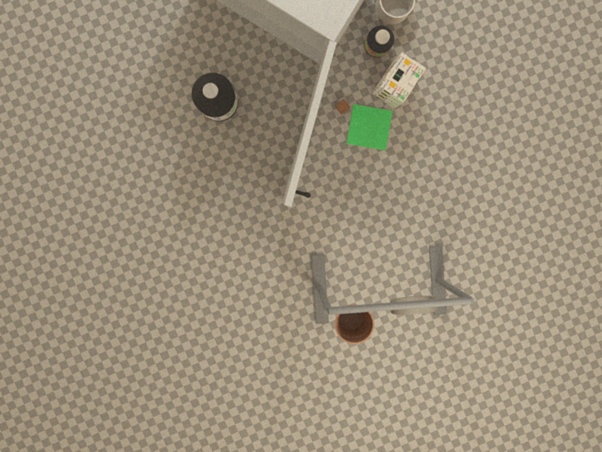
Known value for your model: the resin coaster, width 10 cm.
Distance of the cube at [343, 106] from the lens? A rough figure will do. 235 cm.
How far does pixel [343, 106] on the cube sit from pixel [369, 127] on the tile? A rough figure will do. 8 cm.
